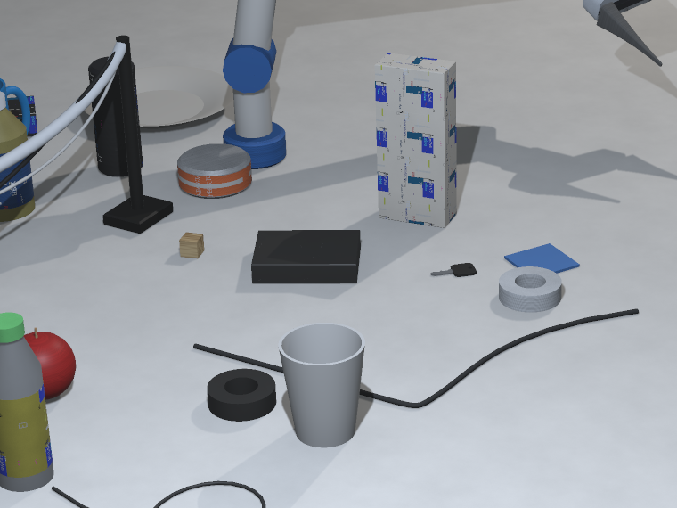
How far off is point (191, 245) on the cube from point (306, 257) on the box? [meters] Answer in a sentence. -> A string stretched from point (306, 257) on the box to point (191, 245) on the cube would measure 0.13 m.
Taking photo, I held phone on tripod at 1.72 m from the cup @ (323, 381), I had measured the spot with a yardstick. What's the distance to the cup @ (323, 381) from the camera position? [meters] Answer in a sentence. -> Seen from the camera, the cup @ (323, 381) lies at a depth of 1.72 m.
